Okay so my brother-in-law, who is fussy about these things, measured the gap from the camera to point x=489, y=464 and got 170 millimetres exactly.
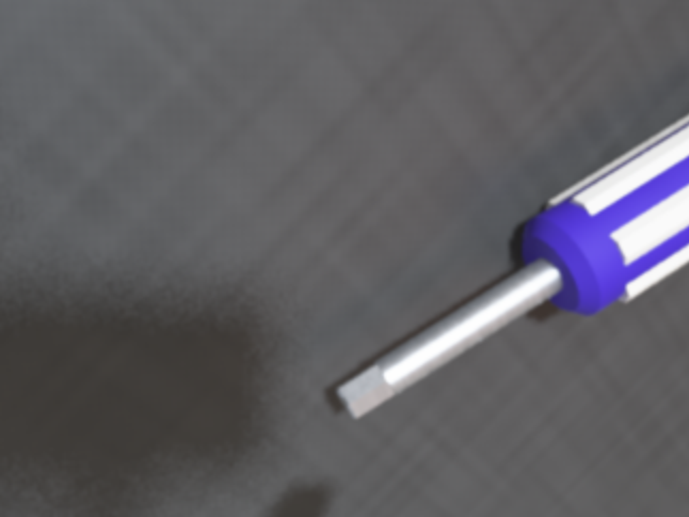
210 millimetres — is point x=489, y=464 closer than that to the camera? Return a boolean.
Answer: true
